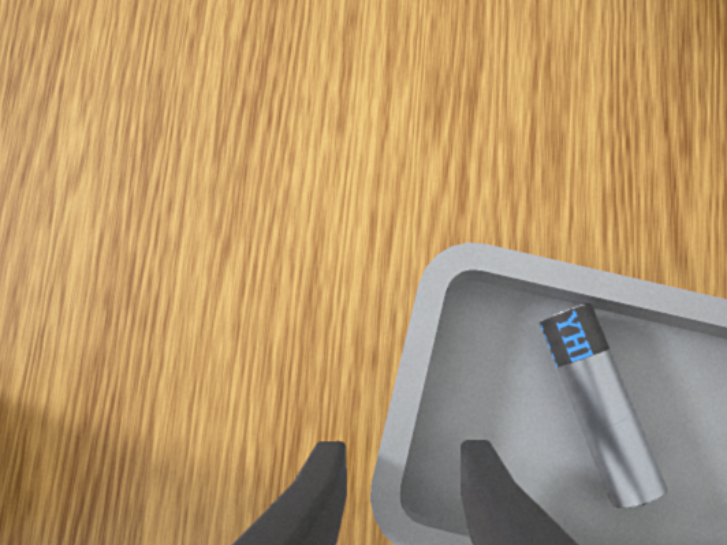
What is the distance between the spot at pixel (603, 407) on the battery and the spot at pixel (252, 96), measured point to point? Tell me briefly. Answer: They're about 5.2 inches apart.
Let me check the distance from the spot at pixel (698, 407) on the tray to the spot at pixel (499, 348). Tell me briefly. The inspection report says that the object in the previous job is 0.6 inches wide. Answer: Just about 2.2 inches.
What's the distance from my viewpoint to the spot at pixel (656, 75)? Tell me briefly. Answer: Maybe 7.2 inches.
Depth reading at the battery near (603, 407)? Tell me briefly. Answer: About 5.8 inches.
